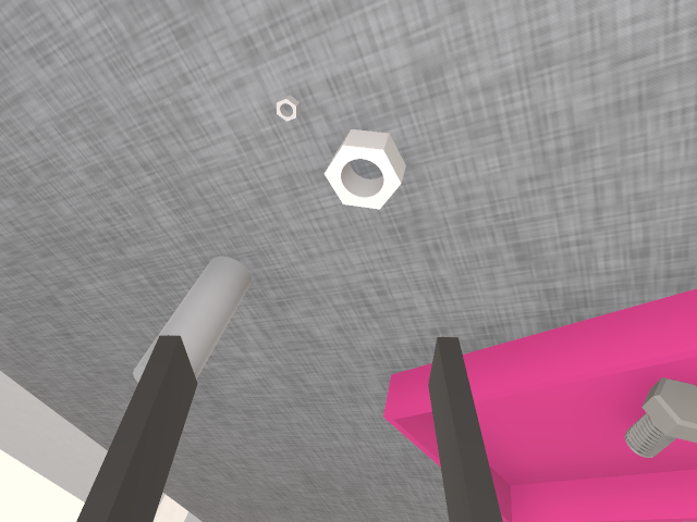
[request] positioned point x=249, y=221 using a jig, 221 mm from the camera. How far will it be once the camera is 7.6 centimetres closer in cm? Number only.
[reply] 14.5
